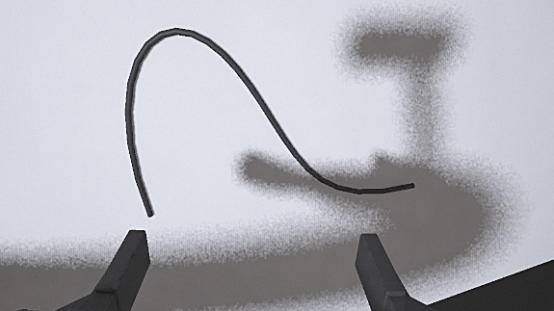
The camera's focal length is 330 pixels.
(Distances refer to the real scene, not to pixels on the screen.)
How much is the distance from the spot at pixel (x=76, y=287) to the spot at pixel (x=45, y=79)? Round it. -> They're about 19 centimeters apart.
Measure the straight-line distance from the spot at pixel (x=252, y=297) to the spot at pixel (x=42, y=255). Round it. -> roughly 18 centimeters
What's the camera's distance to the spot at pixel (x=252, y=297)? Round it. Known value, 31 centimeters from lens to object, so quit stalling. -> 31 centimeters, as you mentioned.
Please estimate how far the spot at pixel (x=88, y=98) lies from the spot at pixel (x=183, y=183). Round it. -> I get 9 centimeters.
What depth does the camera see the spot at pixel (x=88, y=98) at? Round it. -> 21 centimeters from the camera.
